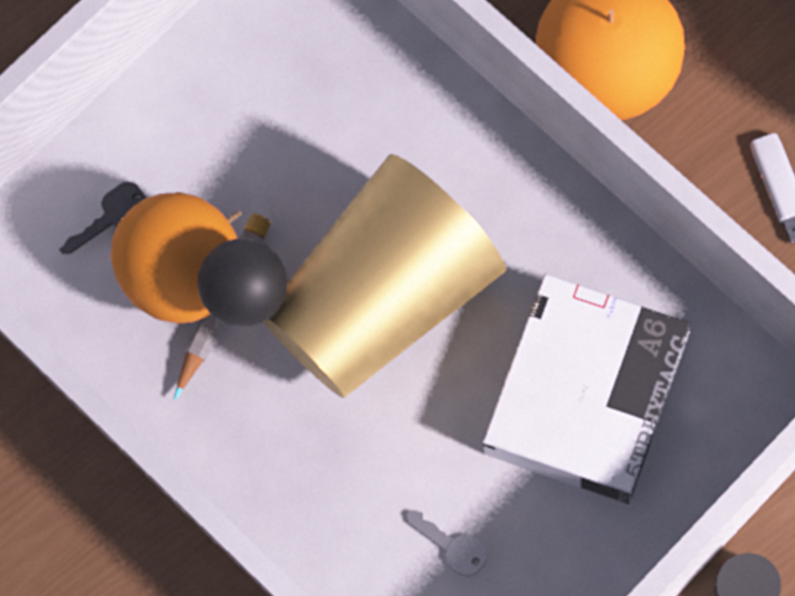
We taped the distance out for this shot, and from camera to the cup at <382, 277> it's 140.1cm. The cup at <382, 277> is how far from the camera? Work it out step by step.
Distance: about 140.1 cm (given)
No estimate is needed, so the answer is 140.1 cm.
